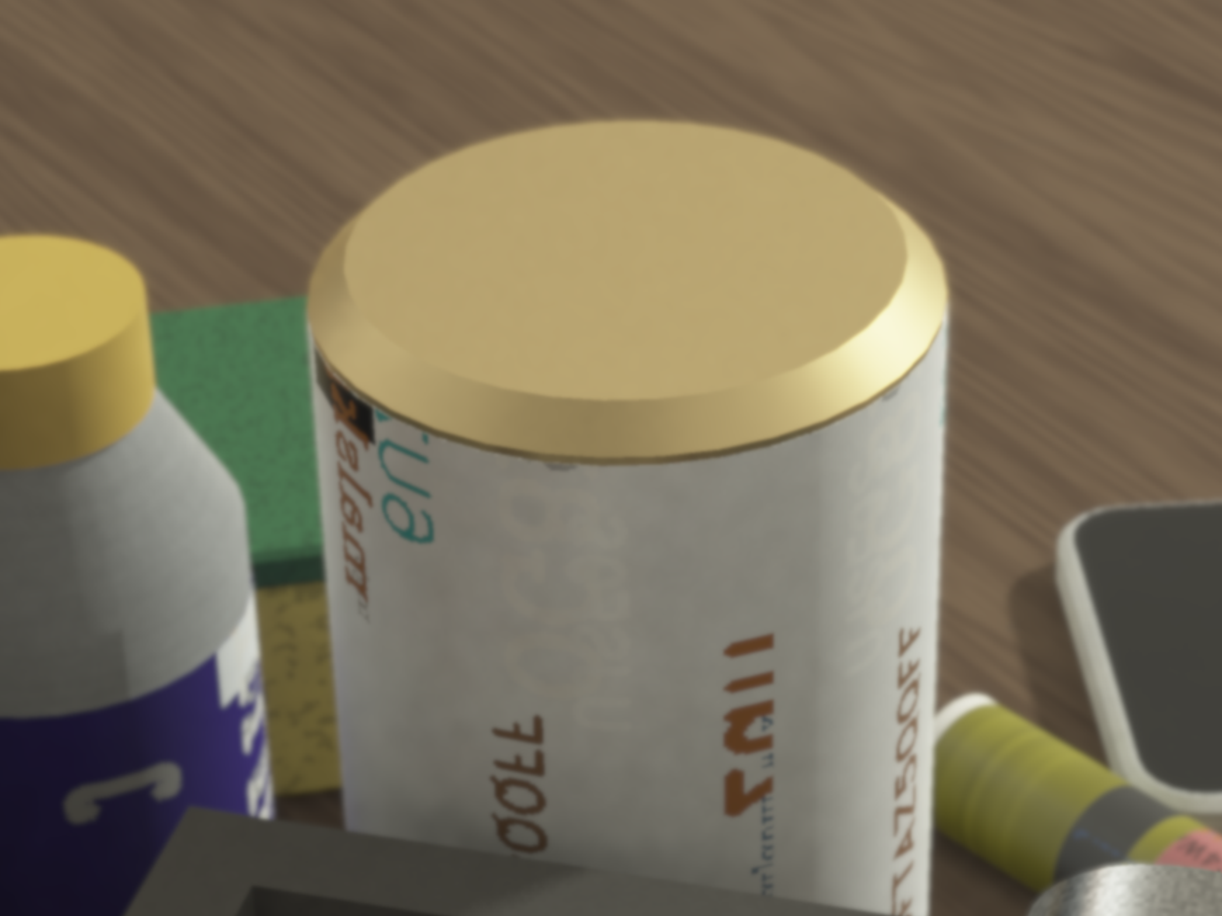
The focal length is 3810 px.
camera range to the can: 37 cm
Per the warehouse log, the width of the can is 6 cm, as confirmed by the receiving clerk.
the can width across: 6 cm
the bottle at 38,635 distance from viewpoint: 40 cm
